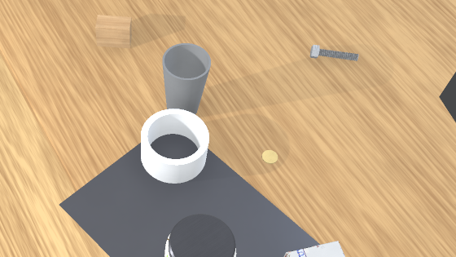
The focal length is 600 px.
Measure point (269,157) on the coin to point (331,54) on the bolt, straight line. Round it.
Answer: 22 centimetres
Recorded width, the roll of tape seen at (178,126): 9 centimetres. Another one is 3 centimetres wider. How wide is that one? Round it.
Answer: 12 centimetres
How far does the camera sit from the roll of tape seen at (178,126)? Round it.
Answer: 86 centimetres
